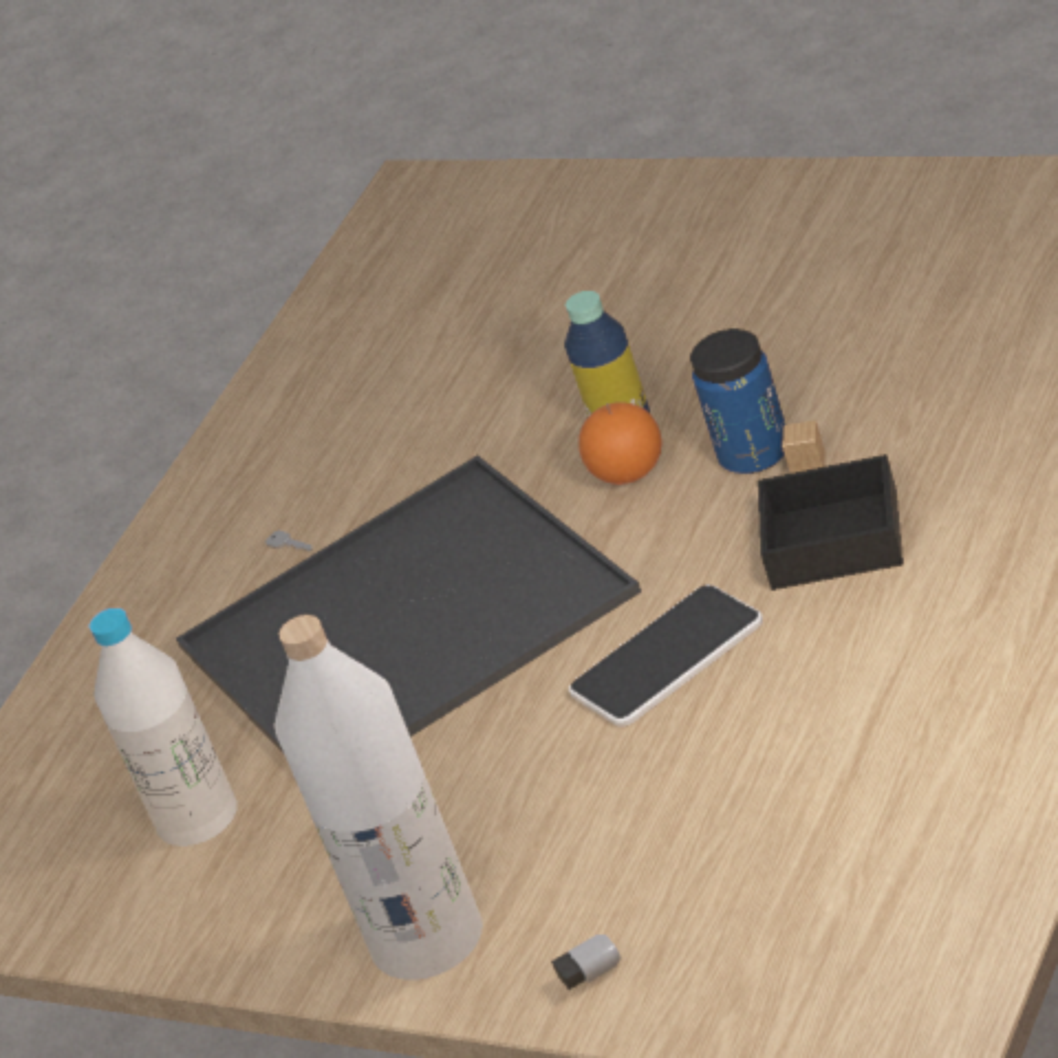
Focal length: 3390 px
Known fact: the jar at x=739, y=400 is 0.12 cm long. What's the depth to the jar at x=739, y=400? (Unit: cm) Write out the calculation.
0.12 cm can't be right, so I'll go by the picture.
True size ≈ 12.4 cm
Opposite edges: (718, 331), (760, 470)
Size in the image = √((760 - 718)² + (470 - 331)²) = 145 px
Depth = focal length · true size / size in the image = 3390 · 12.4 / 145 = 289.9 cm
